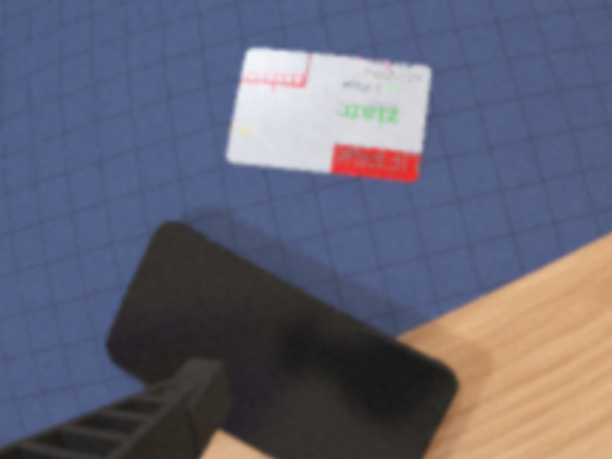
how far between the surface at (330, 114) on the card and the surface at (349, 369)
110 millimetres
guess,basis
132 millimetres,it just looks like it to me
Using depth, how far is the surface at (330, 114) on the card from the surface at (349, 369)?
110 millimetres
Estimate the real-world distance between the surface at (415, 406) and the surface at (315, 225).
87 millimetres
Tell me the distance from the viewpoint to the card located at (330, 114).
247 millimetres
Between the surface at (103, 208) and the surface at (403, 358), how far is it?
154 millimetres
